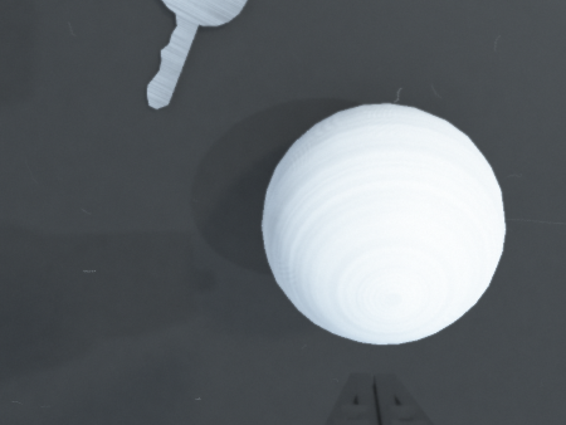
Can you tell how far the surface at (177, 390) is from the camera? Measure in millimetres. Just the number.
235
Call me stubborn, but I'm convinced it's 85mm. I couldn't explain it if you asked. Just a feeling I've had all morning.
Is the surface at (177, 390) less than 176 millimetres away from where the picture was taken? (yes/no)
No
